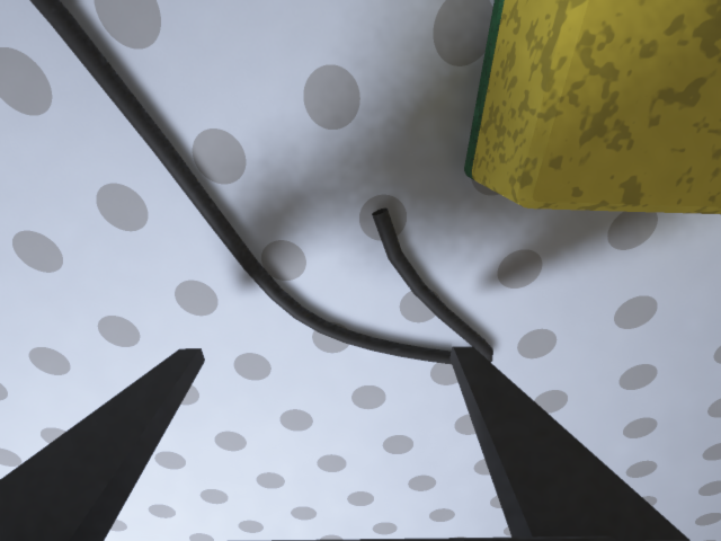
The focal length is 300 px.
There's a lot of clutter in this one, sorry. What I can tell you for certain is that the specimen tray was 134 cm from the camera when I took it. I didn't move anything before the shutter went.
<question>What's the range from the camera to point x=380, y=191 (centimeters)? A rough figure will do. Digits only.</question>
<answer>10</answer>
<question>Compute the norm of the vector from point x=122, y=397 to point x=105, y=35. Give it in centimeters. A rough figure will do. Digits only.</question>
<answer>9</answer>
